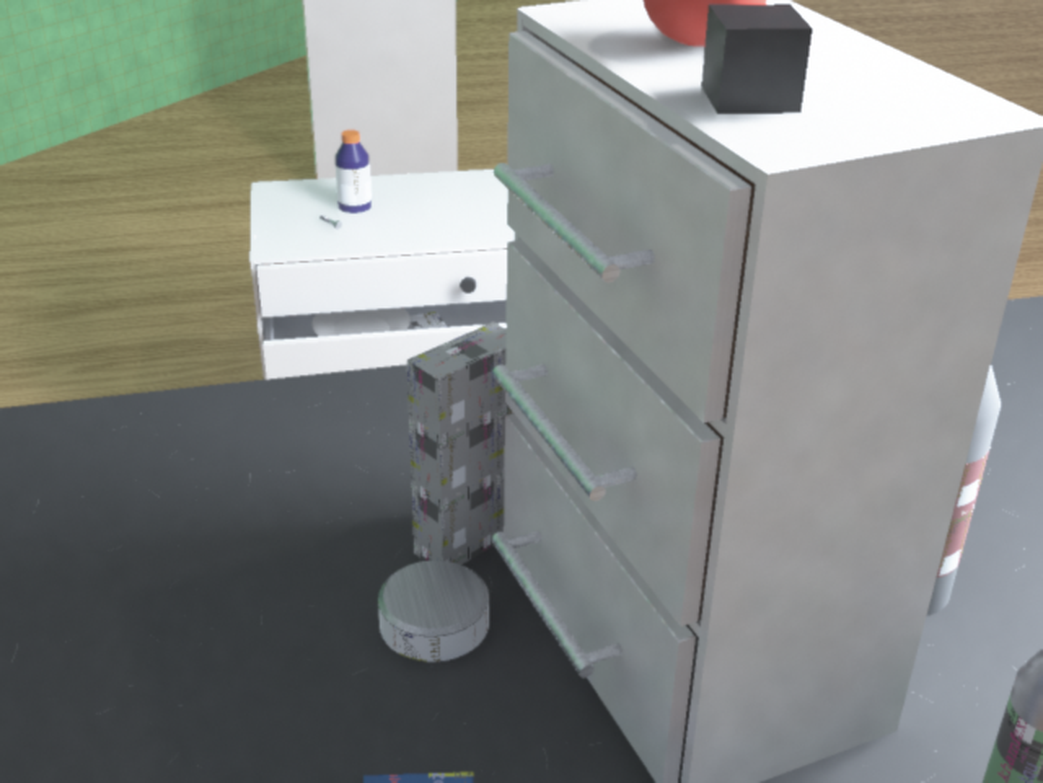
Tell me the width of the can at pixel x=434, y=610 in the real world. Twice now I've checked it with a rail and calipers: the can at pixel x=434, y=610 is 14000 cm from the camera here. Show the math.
14000 cm can't be right, so I'll go by the picture.
Depth ≈ 94.8 cm
Edge pixels: (378, 611), (488, 611)
Span in pixels = 488 - 378 = 110 px
Focal length ≈ 1250 px
Physical span = depth · span in pixels / focal length = 94.8 · 110 / 1250 = 8.3 cm
